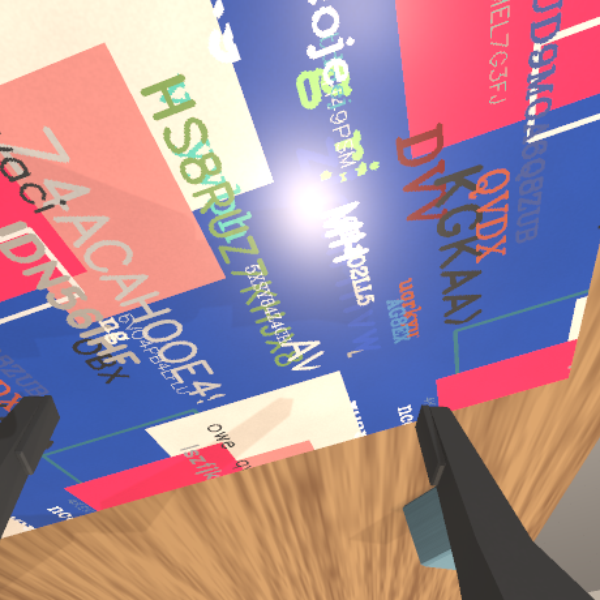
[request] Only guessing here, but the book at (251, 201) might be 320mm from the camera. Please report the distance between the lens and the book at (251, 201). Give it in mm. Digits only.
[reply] 109
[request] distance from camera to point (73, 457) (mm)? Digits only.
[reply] 165
